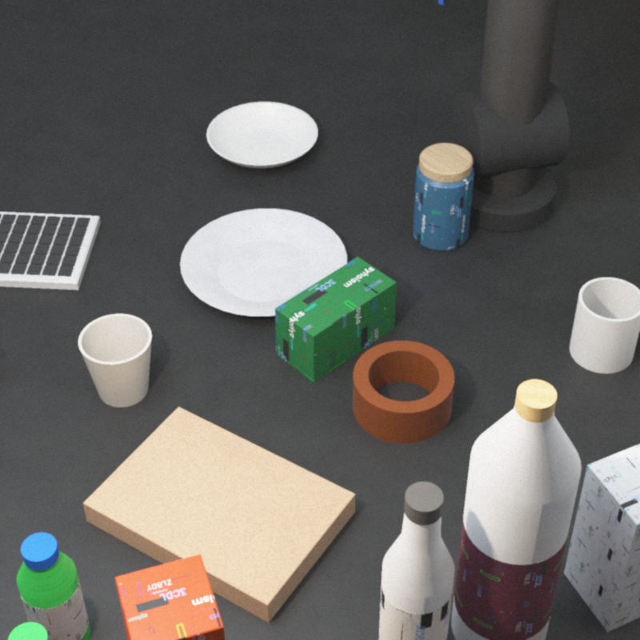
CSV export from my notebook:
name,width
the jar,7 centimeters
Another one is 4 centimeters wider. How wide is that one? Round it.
11 centimeters
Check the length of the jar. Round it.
14 centimeters
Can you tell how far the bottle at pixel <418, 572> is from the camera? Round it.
102 centimeters
